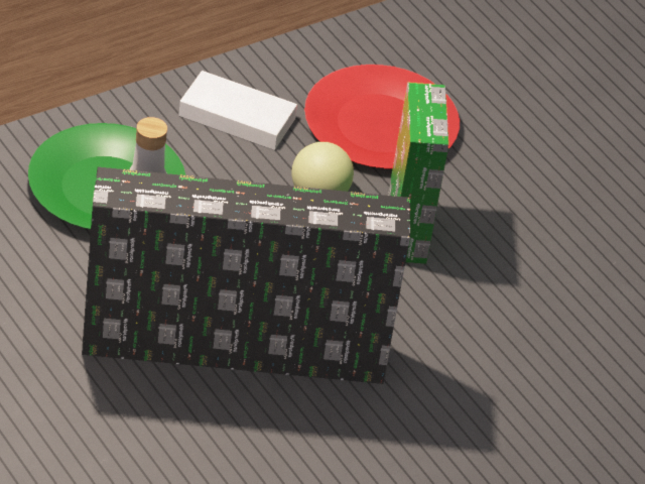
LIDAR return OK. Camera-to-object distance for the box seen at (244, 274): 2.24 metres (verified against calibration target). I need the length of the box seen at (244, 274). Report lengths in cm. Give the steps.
Depth = 224.0 cm (from the question)
Edge pixels: (89, 260), (399, 291)
Size in pixels = √((399 − 89)² + (291 − 260)²) = 312 px
Focal length ≈ 2820 px
True size = depth × size in pixels ÷ focal length = 224.0 × 312 ÷ 2820 = 24.8 cm
